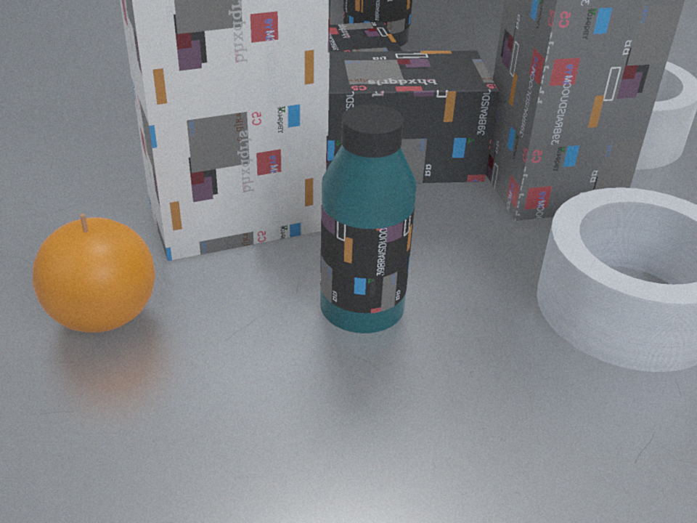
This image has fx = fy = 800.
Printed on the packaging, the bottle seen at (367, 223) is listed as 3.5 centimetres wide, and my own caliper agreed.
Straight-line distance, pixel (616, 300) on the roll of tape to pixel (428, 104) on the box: 14.2 centimetres.
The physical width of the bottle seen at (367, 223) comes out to 3.5 centimetres.
